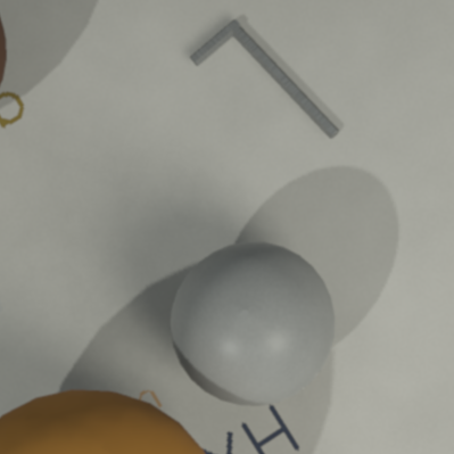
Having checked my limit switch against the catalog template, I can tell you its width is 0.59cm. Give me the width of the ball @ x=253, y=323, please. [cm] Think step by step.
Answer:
Depth: about 27.0 cm
Opposite edges: (171, 323), (333, 323)
Apparent size = 333 - 171 = 162 px
Focal length: about 1070 px
True size = depth * apparent size / focal length = 27.0 * 162 / 1070 = 4.1 cm
